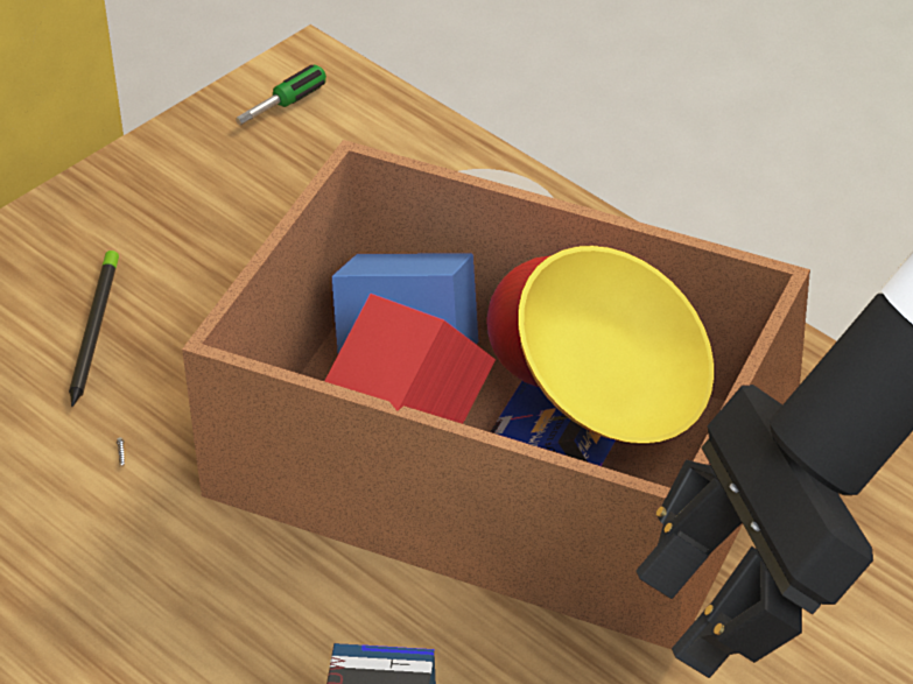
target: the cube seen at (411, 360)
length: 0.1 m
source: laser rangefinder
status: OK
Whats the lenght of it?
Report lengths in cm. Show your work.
Real size: about 10.0 cm (as stated)
Answer: 10.0 cm
